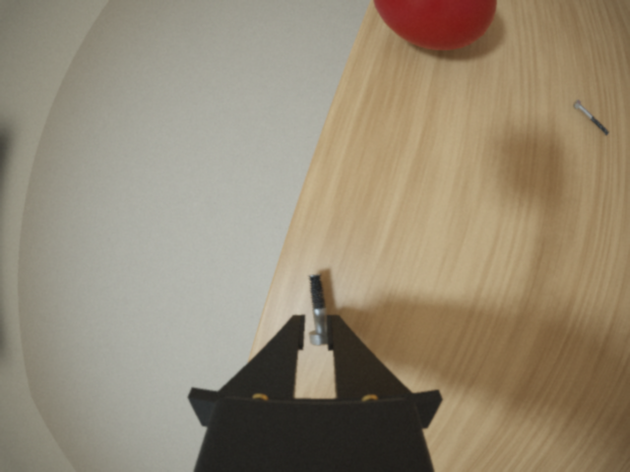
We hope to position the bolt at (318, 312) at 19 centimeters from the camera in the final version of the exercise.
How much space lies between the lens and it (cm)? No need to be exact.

14 centimeters, roughly.

